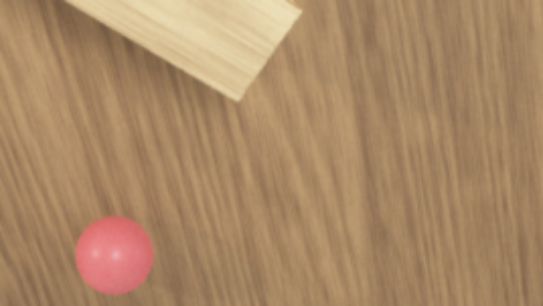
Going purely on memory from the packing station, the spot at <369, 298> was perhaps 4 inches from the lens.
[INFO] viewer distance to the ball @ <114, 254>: 16 inches
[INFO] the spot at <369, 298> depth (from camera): 19 inches
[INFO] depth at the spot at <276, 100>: 17 inches
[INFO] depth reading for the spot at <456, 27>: 17 inches
